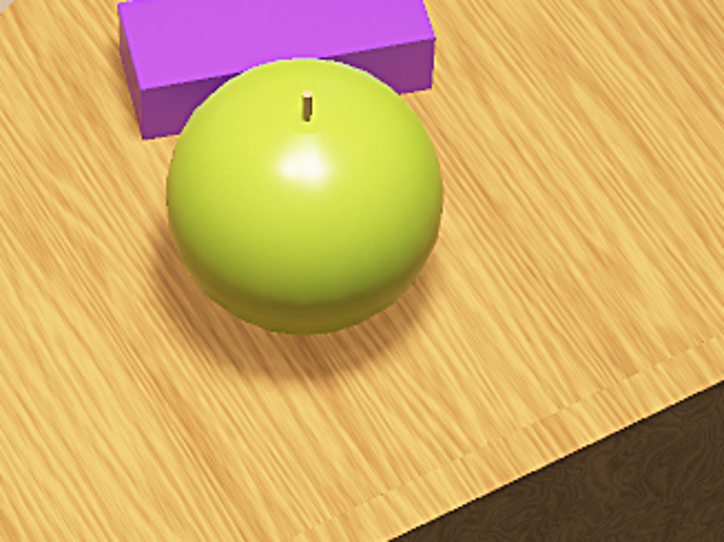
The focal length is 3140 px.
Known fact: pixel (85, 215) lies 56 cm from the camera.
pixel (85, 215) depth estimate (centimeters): 56
